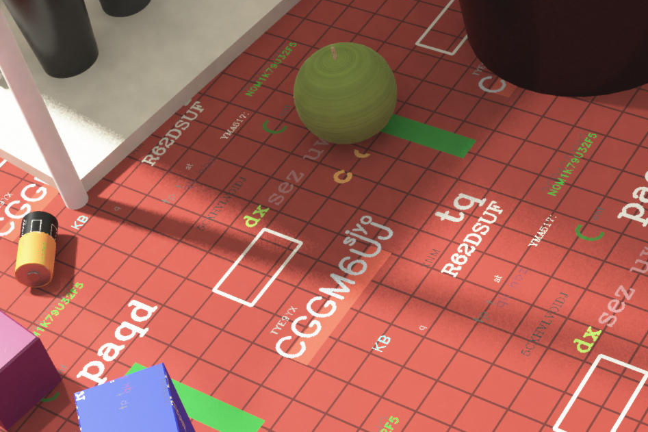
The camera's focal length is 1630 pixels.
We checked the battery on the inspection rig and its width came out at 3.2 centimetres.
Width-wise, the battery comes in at 3.2 centimetres.
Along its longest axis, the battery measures 7.1 centimetres.
